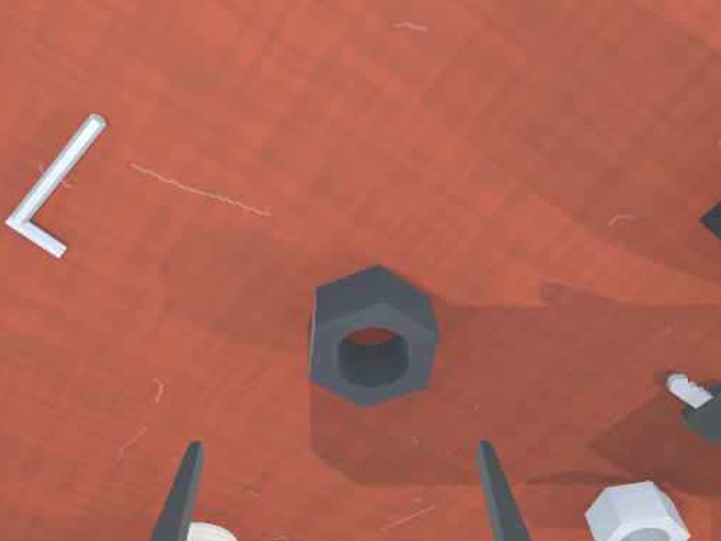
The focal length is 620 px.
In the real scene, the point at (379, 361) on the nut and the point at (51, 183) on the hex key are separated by 4.6 inches, point to point.
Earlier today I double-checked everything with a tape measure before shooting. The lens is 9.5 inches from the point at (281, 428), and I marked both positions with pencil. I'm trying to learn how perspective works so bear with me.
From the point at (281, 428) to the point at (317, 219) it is 3.7 inches.
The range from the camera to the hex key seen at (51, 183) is 6.9 inches.
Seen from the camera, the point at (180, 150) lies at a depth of 6.9 inches.
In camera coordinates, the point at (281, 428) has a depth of 9.5 inches.
